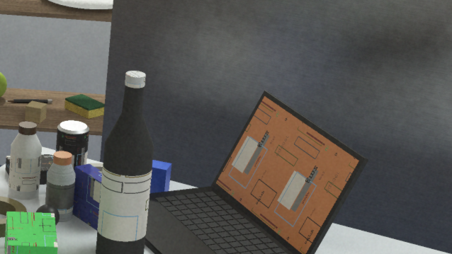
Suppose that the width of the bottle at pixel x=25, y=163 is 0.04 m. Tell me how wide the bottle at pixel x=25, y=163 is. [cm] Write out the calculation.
Real size ≈ 4.0 cm, as given
Answer: 4.0 cm
